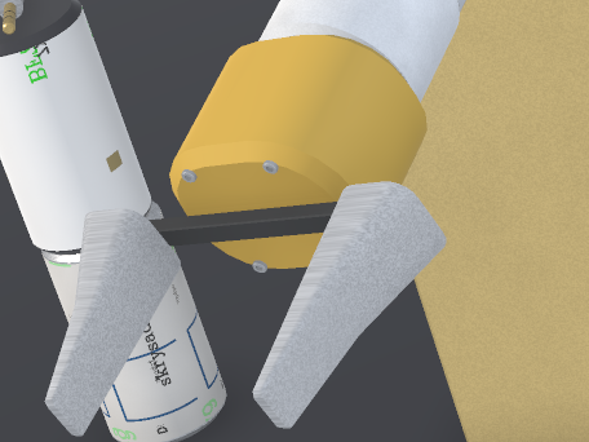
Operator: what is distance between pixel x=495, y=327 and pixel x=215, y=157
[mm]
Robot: 503
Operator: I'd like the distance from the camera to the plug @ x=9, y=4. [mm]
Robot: 1526
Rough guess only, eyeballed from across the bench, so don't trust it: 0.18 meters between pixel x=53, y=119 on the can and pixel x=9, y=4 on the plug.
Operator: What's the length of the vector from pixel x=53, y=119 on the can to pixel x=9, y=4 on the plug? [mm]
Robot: 63
